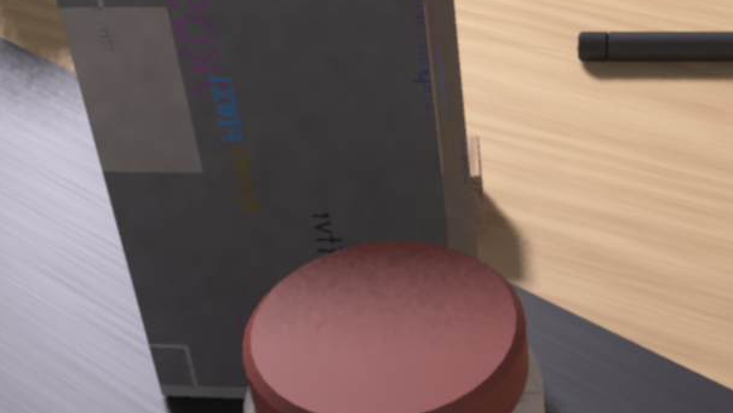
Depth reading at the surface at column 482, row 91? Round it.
The camera is separated from the surface at column 482, row 91 by 65 centimetres.
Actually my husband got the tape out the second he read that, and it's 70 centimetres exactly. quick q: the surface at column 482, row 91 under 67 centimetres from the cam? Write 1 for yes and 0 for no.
0
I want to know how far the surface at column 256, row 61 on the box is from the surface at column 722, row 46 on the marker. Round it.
As the crow flies, the surface at column 256, row 61 on the box to the surface at column 722, row 46 on the marker is 27 centimetres.
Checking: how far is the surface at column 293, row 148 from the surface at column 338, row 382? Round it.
Measured point to point, the surface at column 293, row 148 and the surface at column 338, row 382 are 13 centimetres apart.
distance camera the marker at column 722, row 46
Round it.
Measured from the camera, the marker at column 722, row 46 is 69 centimetres away.
